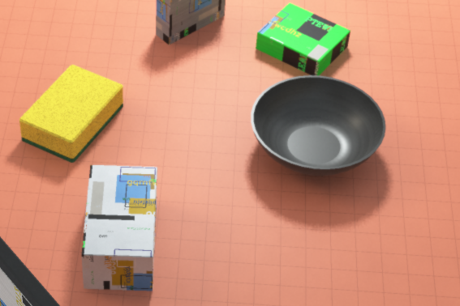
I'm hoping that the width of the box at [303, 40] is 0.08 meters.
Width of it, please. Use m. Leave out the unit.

0.1

